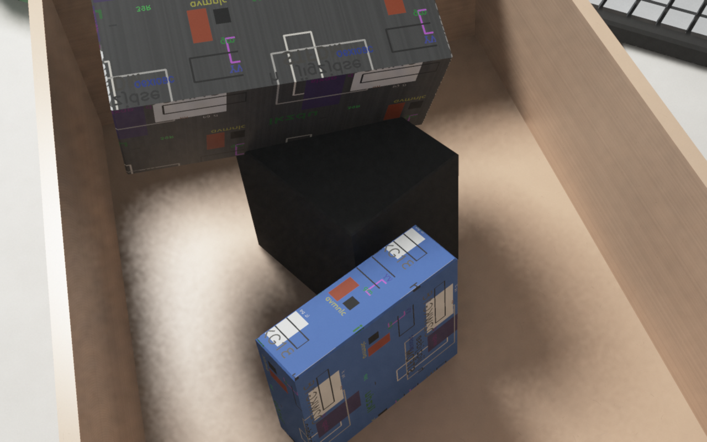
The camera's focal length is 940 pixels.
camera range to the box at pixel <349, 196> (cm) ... 42
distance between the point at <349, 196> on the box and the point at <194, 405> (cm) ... 13
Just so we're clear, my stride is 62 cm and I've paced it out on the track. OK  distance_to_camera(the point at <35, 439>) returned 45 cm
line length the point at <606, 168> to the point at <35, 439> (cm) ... 30
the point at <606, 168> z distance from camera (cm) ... 45
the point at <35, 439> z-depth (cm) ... 45
